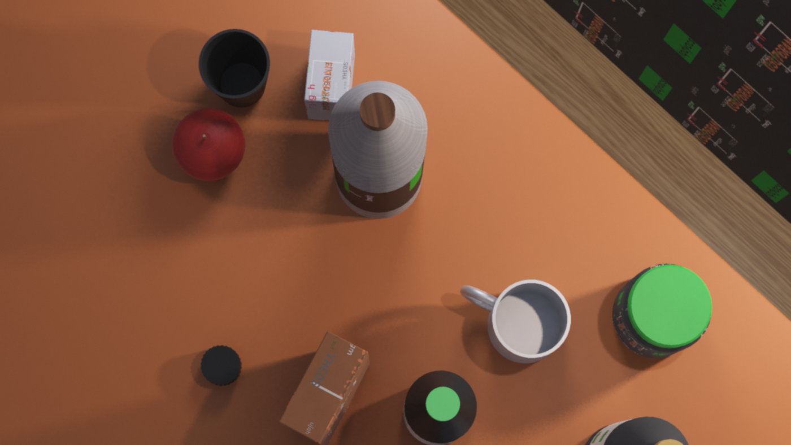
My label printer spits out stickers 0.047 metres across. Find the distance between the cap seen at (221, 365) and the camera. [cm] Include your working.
Actual span ≈ 4.1 cm
Endpoints: (206, 351), (235, 380)
Span in pixels = sqrt((235 - 206)^2 + (380 - 351)^2) = 41 px
Focal length ≈ 1670 px
Depth = focal length * actual span / span in pixels = 1670 * 4.1 / 41 = 167.0 cm
